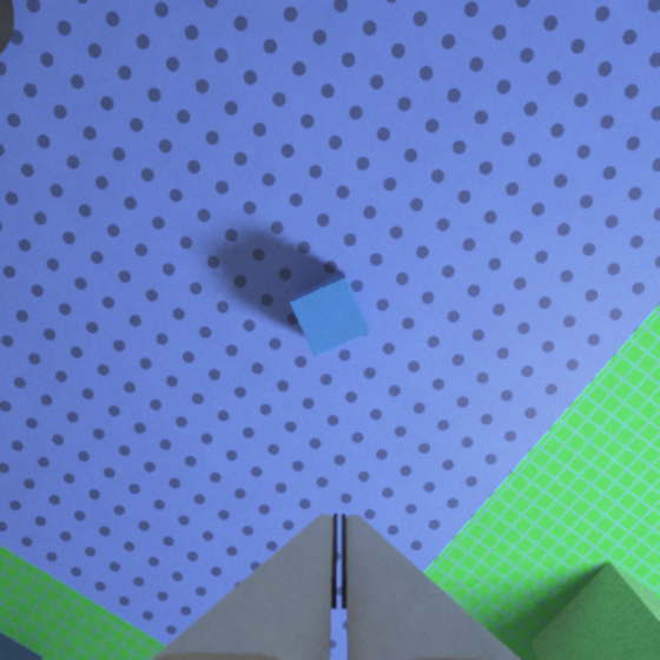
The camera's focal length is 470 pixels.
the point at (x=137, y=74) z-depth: 0.431 meters
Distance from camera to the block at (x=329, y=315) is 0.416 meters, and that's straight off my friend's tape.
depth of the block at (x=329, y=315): 0.416 meters
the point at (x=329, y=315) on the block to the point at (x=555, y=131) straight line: 0.269 meters
